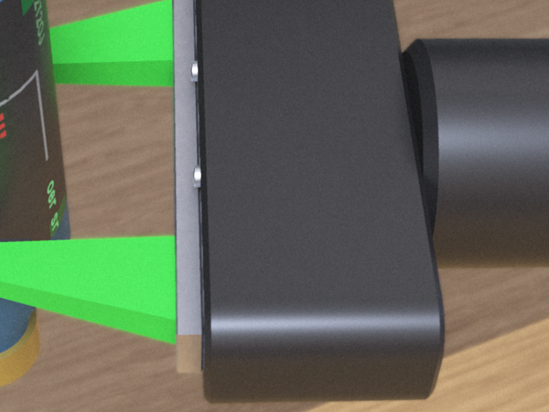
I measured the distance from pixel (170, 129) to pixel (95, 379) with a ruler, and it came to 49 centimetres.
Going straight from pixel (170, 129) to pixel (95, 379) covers 49 centimetres.
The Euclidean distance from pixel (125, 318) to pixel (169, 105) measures 181.8 centimetres.
